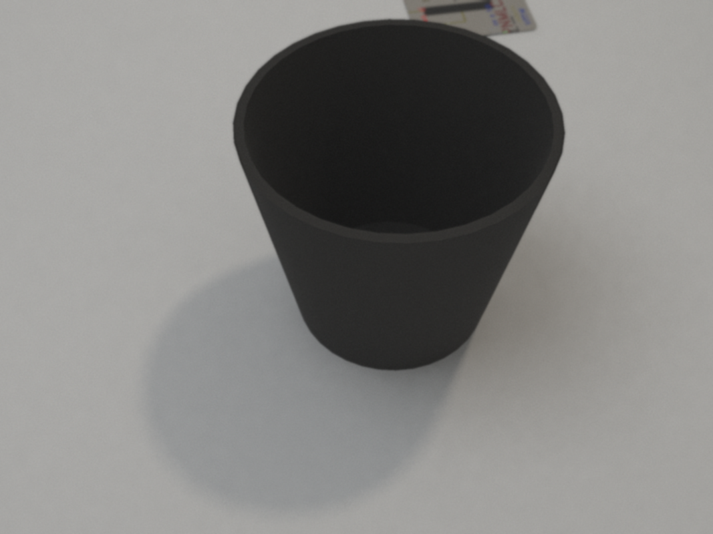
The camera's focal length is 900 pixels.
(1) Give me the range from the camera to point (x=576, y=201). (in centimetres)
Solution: 33.4 centimeters
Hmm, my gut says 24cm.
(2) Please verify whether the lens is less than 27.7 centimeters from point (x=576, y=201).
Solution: no
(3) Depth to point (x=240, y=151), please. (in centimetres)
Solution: 24 centimeters
